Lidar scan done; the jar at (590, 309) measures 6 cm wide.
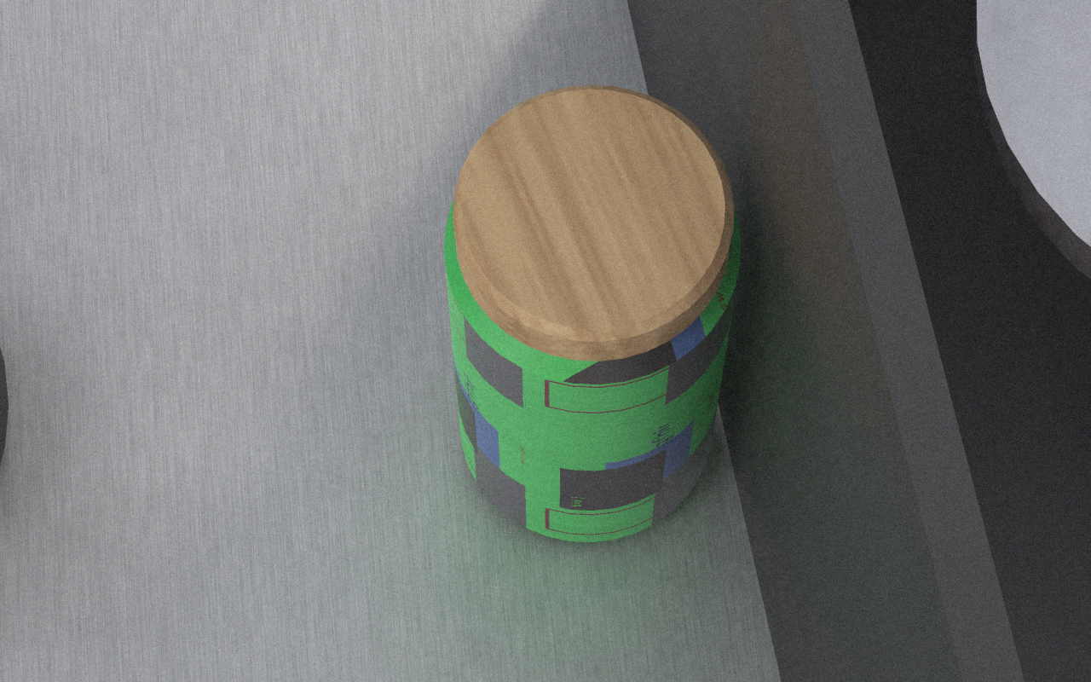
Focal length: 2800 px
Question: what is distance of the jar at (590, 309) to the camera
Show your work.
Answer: Real span = 6.0 cm (your figure)
Opposite edges: (449, 313), (731, 313)
Span in pixels = 731 - 449 = 282 px
Depth = focal length × real span / span in pixels = 2800 × 6.0 / 282 = 59.6 cm
